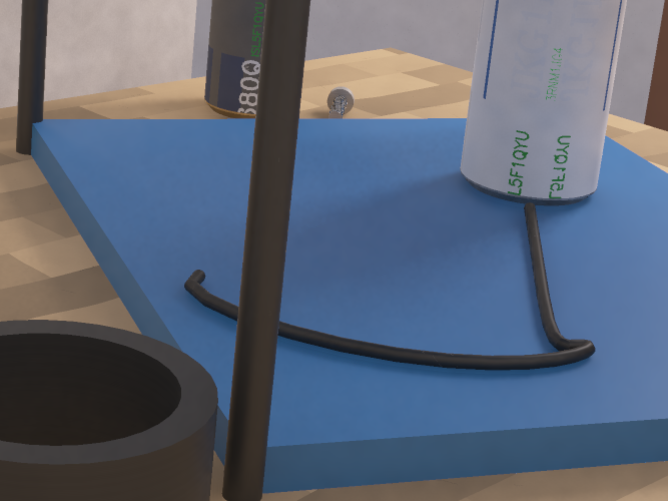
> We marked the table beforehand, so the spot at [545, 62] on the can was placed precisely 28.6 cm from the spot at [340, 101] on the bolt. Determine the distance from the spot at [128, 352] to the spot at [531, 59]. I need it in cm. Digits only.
43.5
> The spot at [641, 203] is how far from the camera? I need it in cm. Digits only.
112.5
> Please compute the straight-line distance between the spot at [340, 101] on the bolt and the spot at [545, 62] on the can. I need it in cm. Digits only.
28.6
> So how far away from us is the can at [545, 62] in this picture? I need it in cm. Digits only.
106.3
